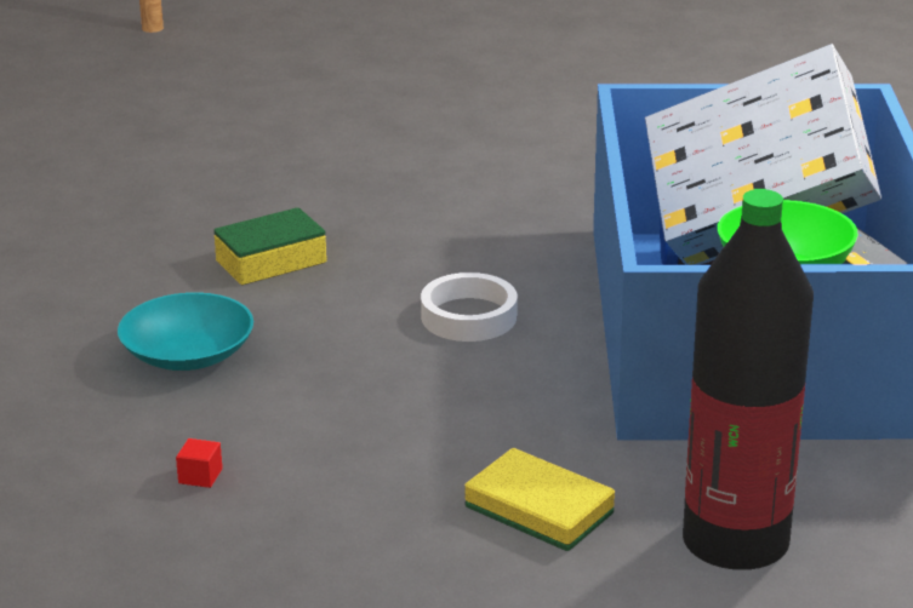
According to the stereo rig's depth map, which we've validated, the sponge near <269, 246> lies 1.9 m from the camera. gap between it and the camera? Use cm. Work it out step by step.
Depth ~ 190.0 cm, as given
So the depth is 190.0 cm.
